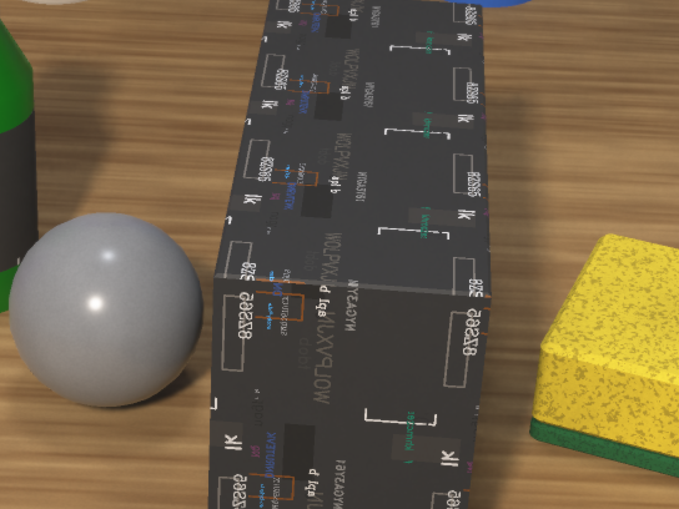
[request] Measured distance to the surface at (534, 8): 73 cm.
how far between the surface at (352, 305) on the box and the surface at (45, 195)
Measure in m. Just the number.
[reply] 0.214
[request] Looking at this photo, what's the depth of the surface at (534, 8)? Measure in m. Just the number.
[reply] 0.73
